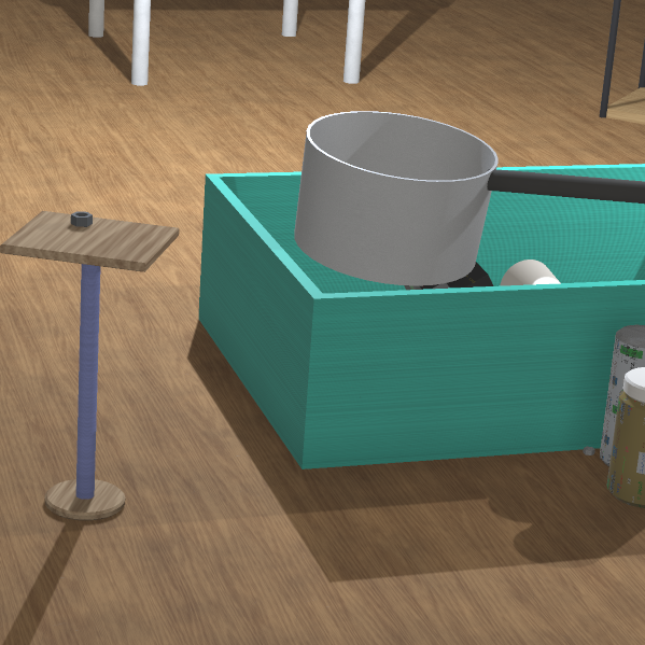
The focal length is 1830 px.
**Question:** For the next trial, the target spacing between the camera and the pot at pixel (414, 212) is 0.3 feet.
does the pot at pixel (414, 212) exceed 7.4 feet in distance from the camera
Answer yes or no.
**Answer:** No

